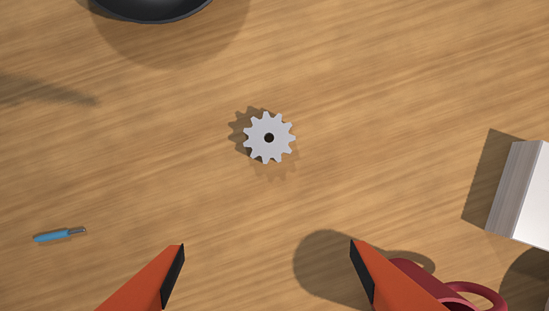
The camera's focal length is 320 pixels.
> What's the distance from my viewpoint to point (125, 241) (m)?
0.344 meters
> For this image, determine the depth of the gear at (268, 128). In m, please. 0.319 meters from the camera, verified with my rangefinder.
0.319 meters
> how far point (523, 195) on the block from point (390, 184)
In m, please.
0.12 meters
